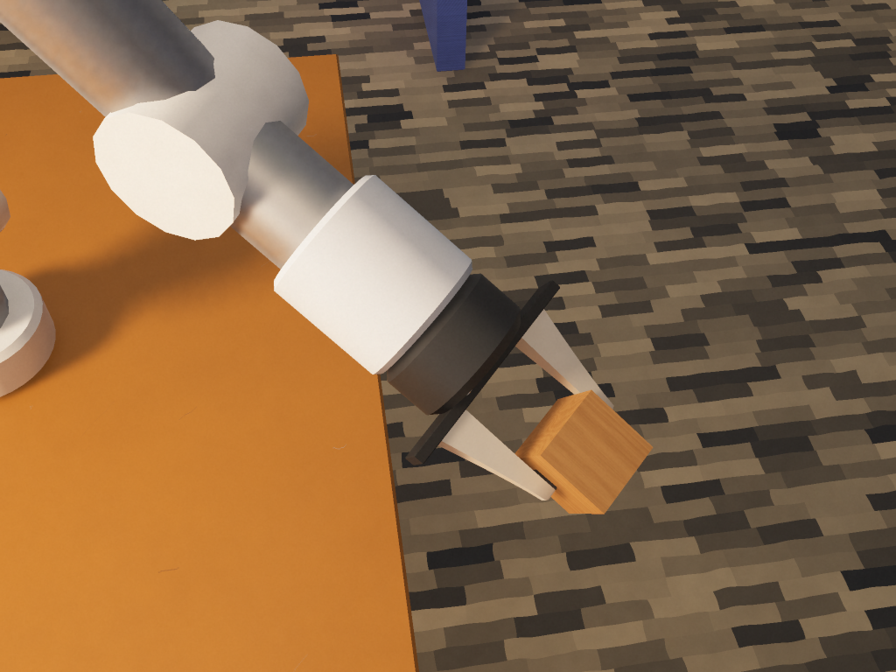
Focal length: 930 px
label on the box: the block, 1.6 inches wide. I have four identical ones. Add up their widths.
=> It works out to 6.4 inches.
